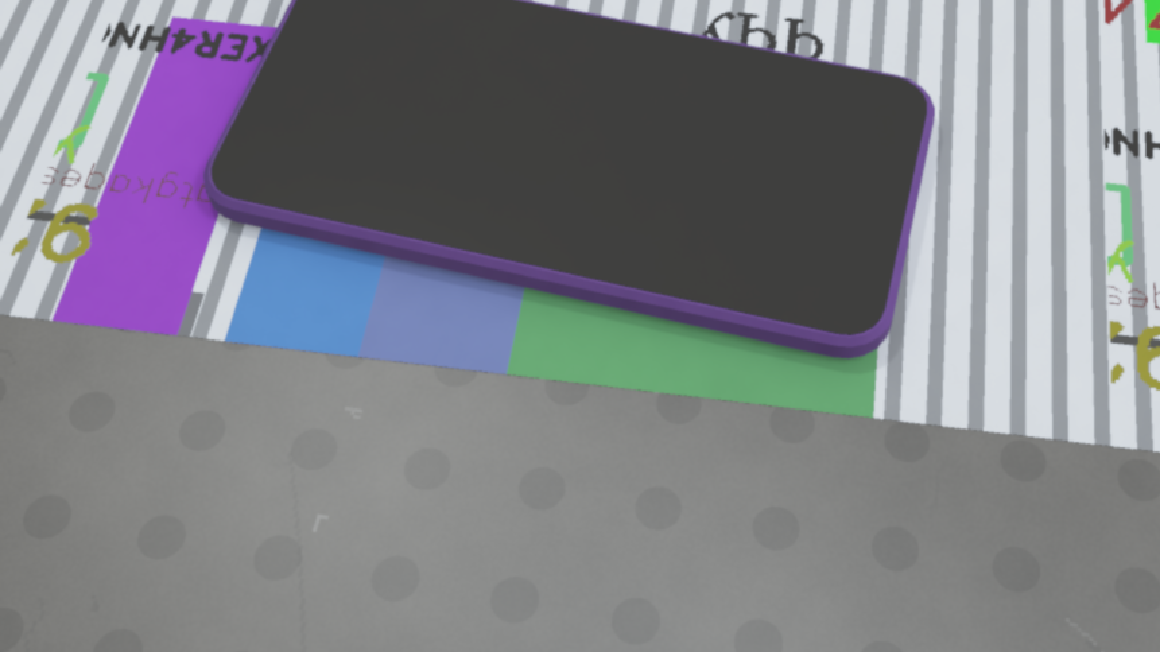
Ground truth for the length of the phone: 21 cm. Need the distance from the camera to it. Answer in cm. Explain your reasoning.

Actual size = 21.0 cm, as given
Endpoints: (247, 86), (911, 225)
Size in pixels = √((911 - 247)² + (225 - 86)²) = 678 px
Focal length ≈ 1750 px
Depth = focal length × actual size / size in pixels = 1750 × 21.0 / 678 = 54.2 cm
